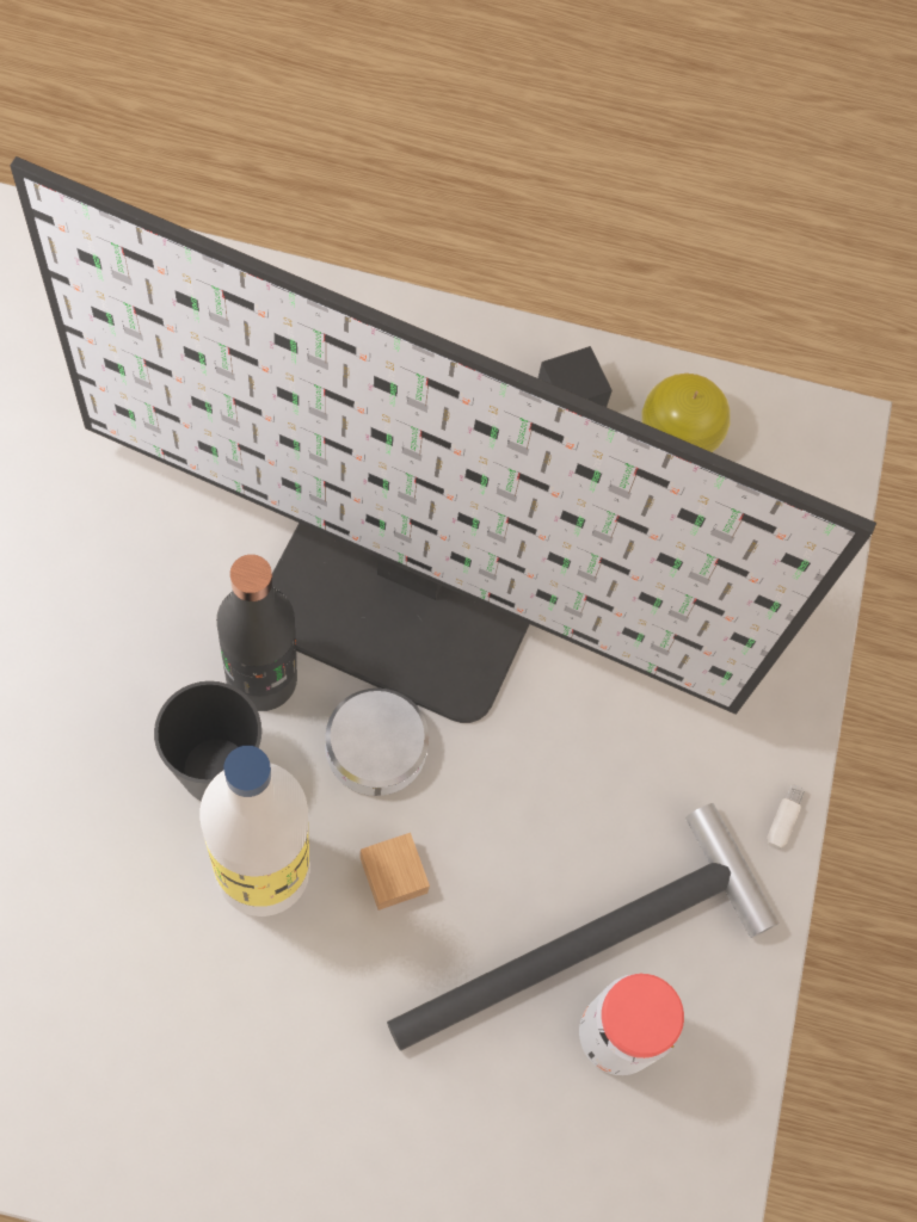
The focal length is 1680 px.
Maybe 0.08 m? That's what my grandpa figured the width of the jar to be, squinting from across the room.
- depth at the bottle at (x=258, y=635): 1.26 m
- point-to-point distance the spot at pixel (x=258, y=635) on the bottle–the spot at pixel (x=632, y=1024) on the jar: 0.4 m
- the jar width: 0.06 m
